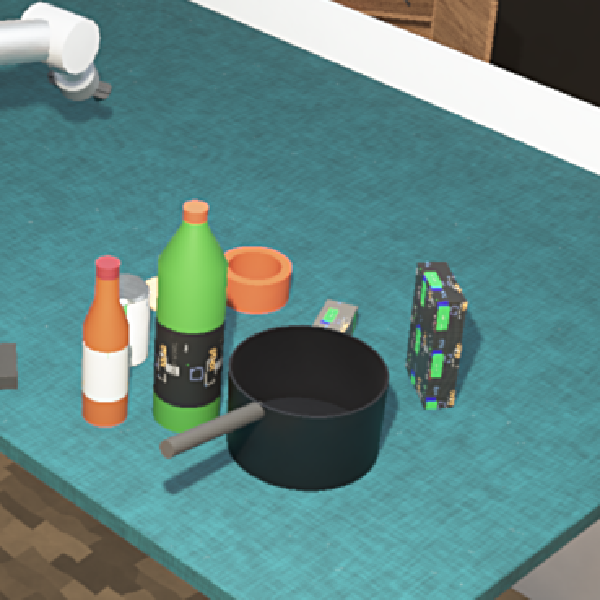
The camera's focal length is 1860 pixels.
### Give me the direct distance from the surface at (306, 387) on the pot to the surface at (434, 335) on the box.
0.6 feet

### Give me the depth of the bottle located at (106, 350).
7.7 feet

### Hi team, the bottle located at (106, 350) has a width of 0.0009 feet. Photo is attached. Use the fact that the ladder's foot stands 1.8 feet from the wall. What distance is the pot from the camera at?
8 feet

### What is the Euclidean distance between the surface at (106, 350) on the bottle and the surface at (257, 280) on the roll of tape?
1.2 feet

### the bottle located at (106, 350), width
0.0009 feet can't be right. It looks like about 0.2 feet.

